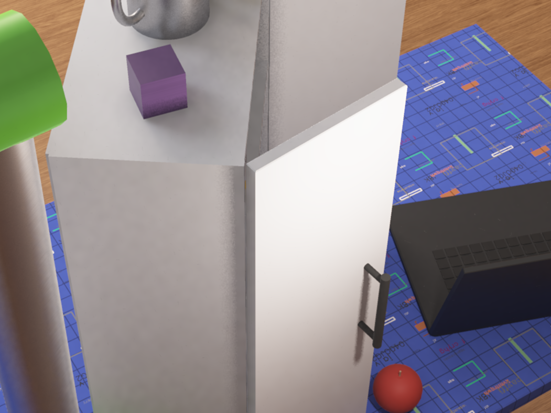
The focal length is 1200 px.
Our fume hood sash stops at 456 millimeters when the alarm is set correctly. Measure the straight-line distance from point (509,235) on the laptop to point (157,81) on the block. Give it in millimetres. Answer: Approx. 864 millimeters.
